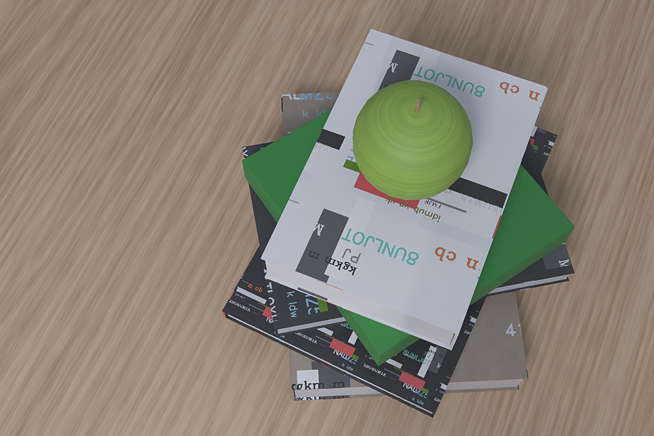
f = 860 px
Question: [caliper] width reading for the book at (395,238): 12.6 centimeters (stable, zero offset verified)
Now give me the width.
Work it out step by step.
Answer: Real size = 12.6 cm (your figure)
No estimate is needed, so the answer is 12.6 cm.
